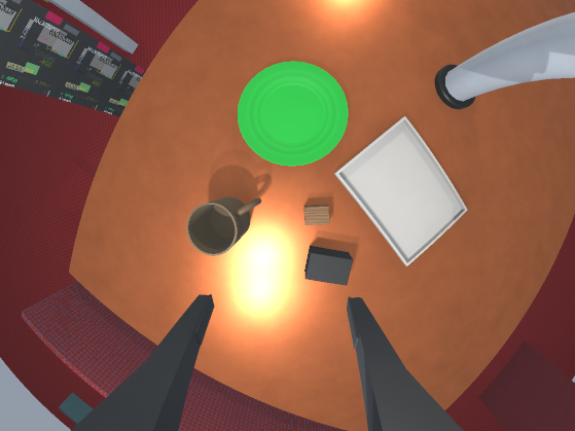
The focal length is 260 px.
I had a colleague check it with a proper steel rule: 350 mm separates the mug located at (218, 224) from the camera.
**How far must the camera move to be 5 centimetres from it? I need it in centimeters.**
30 centimetres

